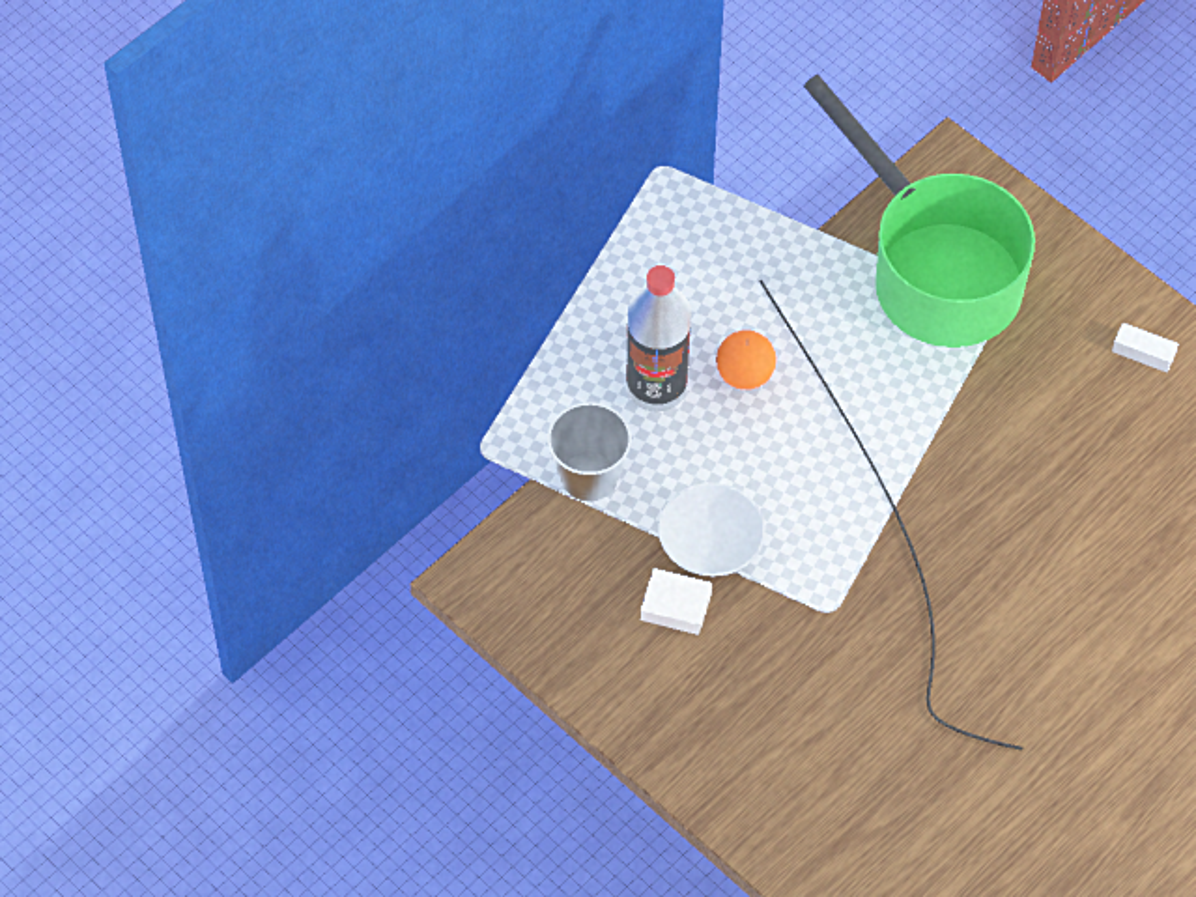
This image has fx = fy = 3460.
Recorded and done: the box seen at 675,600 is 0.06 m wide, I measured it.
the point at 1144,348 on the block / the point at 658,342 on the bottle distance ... 0.53 m.
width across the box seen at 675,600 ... 0.06 m.
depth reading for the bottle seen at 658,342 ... 3.49 m.
